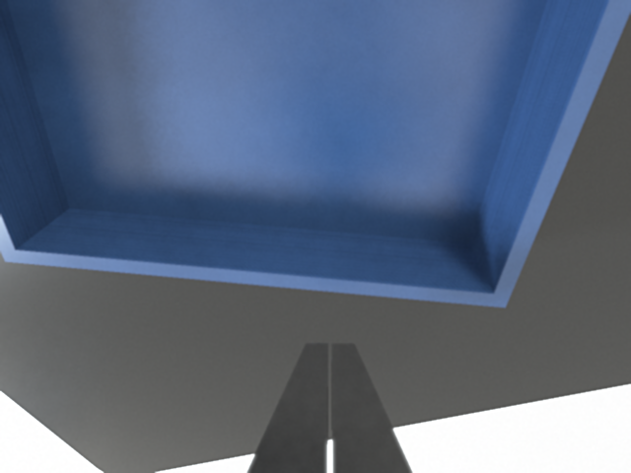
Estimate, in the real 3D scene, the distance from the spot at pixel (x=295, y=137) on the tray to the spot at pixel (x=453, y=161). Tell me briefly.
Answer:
Roughly 5 centimeters.
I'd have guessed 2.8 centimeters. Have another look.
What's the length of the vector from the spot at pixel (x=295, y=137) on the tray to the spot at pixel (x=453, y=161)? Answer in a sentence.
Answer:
The distance is about 5 centimeters.
